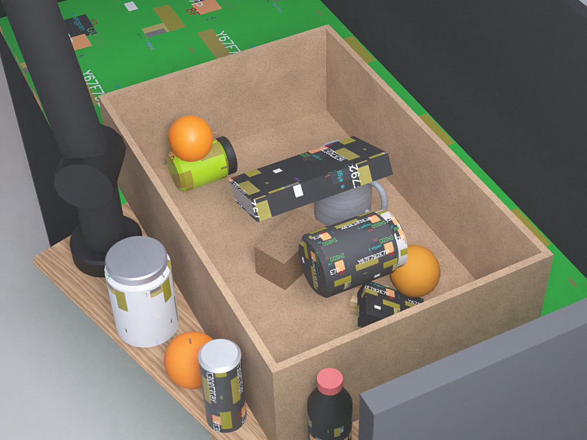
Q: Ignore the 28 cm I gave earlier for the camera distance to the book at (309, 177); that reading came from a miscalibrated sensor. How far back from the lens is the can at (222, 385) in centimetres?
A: 128
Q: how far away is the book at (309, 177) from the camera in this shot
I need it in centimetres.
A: 141
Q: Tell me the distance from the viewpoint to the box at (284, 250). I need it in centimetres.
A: 151
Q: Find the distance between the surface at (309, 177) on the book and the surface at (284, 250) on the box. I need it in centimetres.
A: 14
